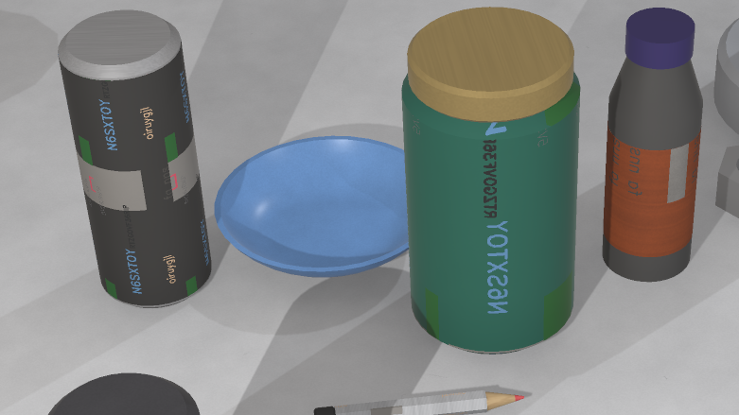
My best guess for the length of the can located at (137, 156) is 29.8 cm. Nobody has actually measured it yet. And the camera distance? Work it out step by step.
Physical size ≈ 13.9 cm
Edges: (112, 10), (168, 306)
Size in pixels = sqrt((168 - 112)^2 + (306 - 10)^2) = 301 px
Focal length ≈ 1850 px
Distance from the camera = focal length * physical size / size in pixels = 1850 * 13.9 / 301 = 85.4 cm
